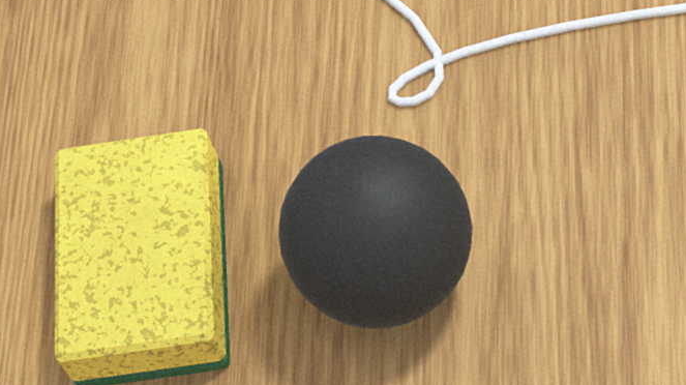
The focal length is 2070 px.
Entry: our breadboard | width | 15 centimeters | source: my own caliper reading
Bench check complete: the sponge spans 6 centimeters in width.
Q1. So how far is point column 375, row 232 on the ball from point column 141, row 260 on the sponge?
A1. 10 centimeters

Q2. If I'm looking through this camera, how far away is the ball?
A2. 69 centimeters

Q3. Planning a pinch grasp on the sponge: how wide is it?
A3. 6 centimeters

